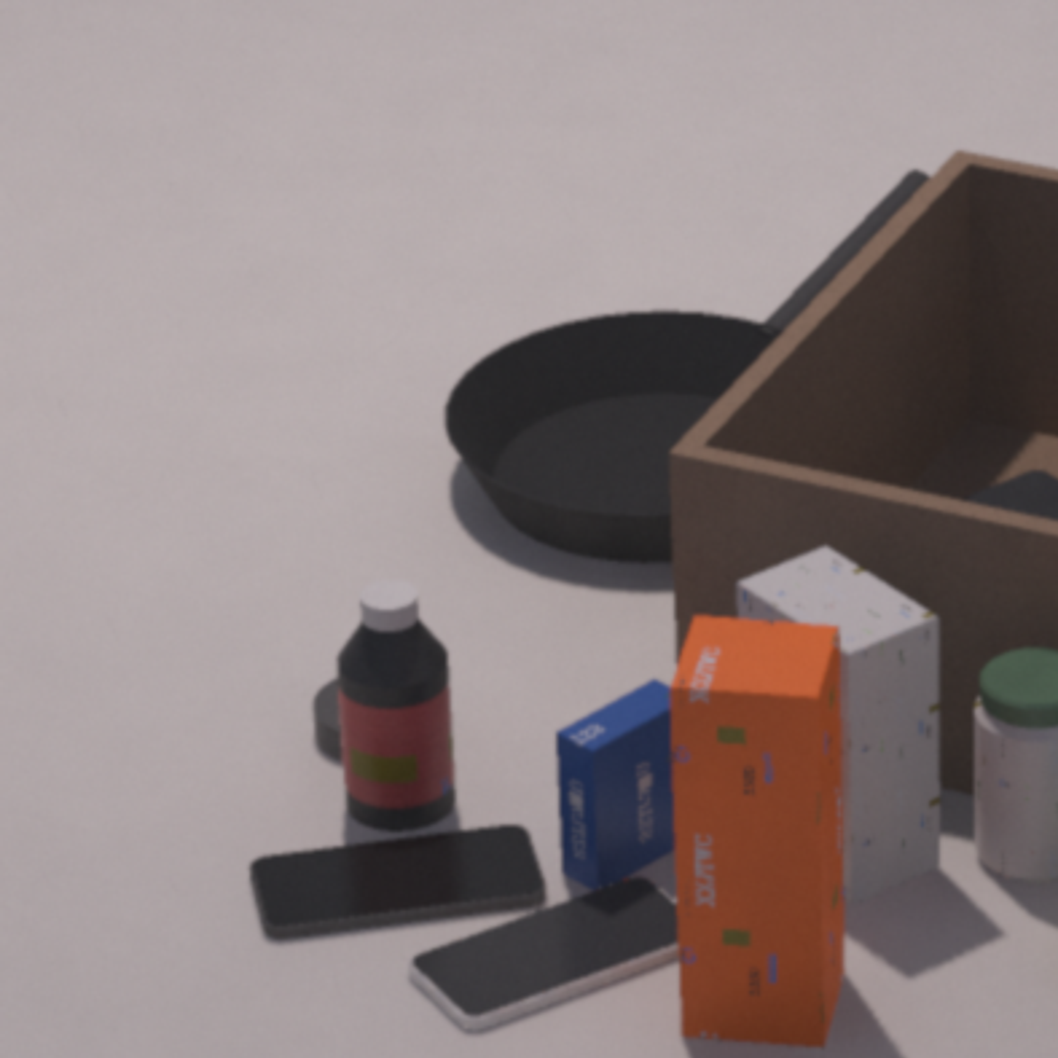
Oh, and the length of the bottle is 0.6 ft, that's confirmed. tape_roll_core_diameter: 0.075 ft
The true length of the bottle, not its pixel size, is 0.6 ft.
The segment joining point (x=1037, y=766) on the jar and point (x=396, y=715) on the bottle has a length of 1.5 ft.
